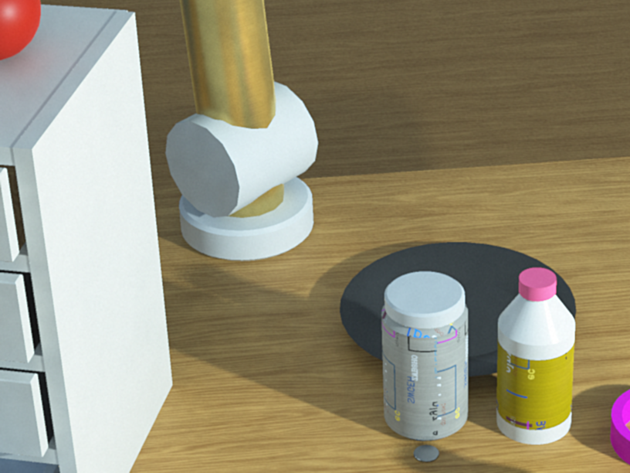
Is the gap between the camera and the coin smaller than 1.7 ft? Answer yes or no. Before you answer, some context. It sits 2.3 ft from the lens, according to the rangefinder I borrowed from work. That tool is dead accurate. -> No
